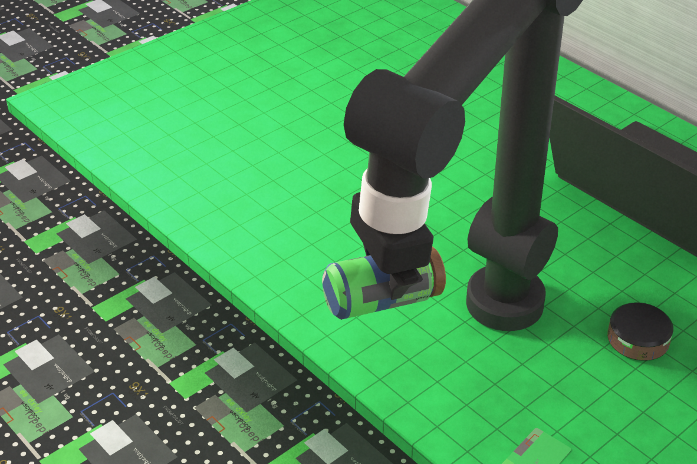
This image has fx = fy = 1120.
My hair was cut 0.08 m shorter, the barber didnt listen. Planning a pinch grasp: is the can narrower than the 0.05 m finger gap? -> nope
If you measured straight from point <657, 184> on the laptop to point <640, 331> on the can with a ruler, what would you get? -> 0.23 m
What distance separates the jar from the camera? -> 1.23 m
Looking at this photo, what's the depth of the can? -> 1.52 m
